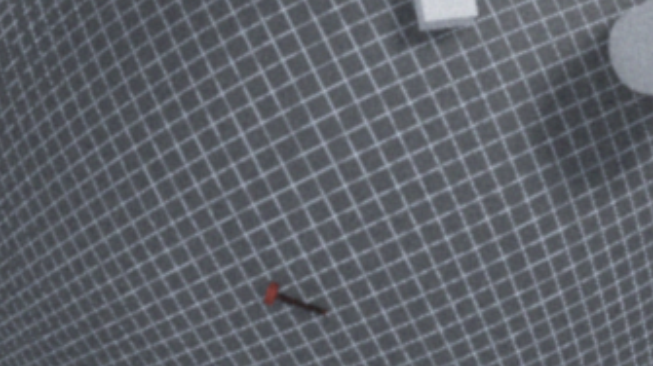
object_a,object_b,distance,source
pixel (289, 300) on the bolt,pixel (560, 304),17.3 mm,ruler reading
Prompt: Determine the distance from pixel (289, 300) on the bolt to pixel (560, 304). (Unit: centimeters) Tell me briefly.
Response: I think there's been a mix-up: it looks like 17.3 centimeters, not 17.3 mm.

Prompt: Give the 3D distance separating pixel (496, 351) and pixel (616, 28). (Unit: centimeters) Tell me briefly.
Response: Somewhere around 21.8 centimeters.

